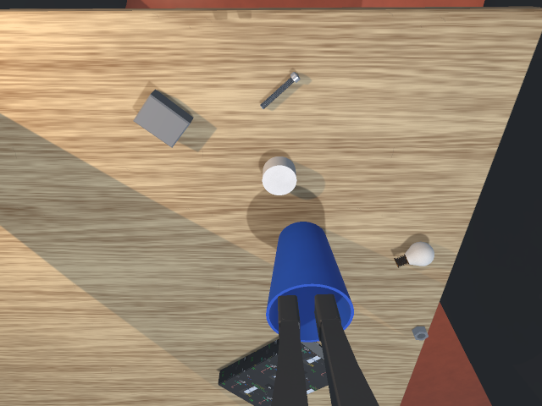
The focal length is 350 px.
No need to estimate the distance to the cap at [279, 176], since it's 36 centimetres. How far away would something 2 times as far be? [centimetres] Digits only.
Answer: 72
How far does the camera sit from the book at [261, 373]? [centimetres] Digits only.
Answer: 55
